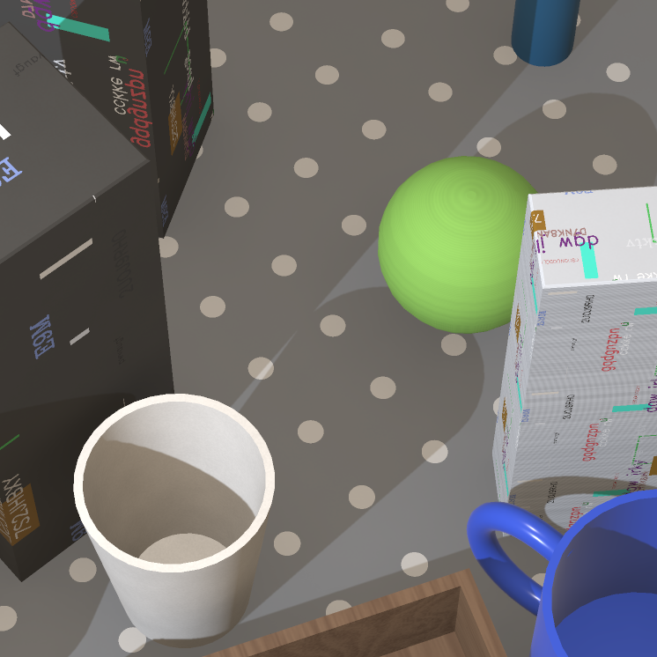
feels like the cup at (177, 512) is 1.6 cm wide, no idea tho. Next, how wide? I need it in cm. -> 6.4 cm
